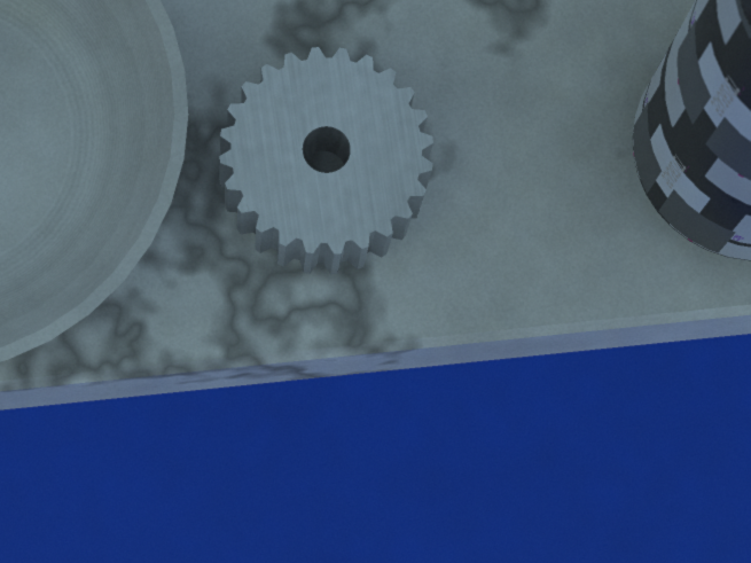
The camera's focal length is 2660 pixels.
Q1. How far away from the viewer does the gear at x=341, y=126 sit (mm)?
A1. about 581 mm

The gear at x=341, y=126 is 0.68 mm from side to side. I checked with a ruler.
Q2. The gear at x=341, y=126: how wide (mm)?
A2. About 45 mm, going by the photo. Is 0.68 mm a typo?

